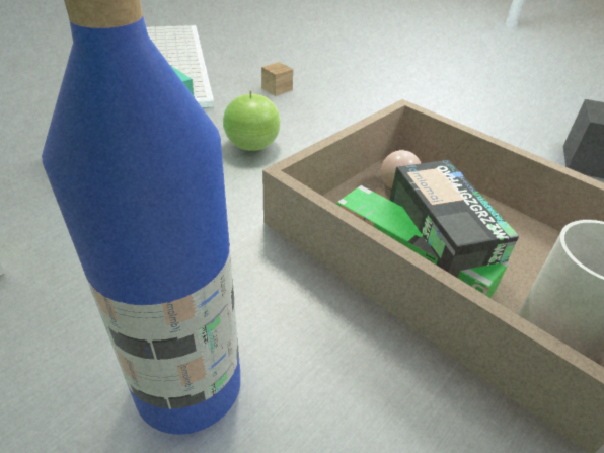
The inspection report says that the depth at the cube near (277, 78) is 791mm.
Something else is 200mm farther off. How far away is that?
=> Going by the figure you gave, it's 991mm.
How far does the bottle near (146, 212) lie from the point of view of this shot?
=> The camera is 222mm from the bottle near (146, 212).
